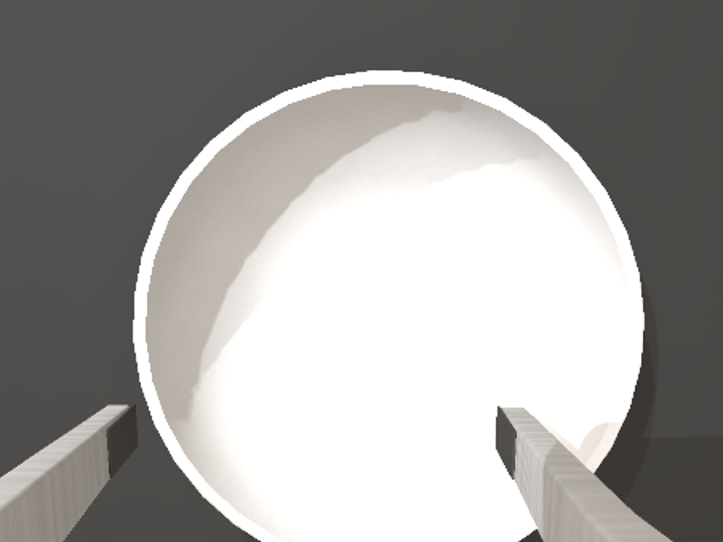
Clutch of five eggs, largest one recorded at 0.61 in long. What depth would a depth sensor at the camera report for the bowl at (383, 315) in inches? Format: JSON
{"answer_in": 6.6}
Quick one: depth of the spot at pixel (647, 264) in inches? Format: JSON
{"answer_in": 6.6}
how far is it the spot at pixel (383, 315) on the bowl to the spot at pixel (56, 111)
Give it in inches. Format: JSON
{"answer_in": 4.7}
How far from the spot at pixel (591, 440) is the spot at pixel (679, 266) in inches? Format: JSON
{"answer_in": 2.6}
